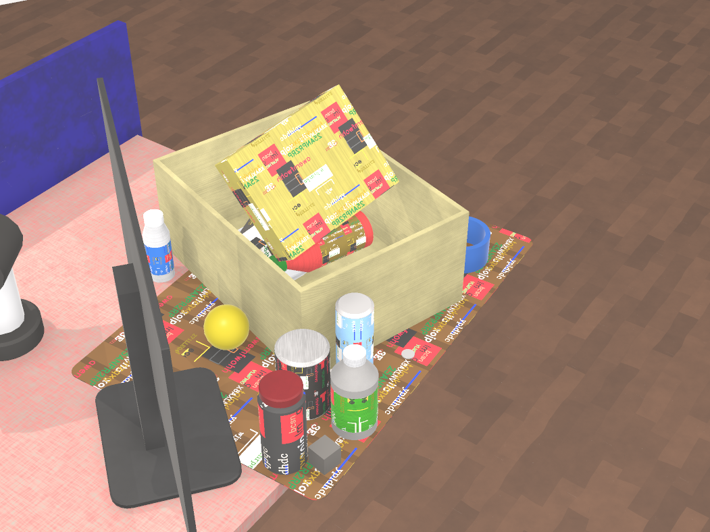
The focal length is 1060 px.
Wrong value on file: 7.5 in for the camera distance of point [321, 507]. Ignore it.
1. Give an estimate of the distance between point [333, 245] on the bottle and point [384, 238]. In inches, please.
6.3
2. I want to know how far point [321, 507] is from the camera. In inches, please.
83
